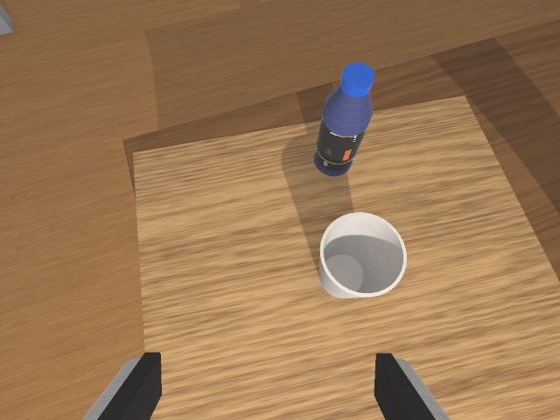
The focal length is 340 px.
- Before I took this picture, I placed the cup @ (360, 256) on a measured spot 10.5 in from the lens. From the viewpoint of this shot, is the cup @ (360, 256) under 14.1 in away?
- Yes.
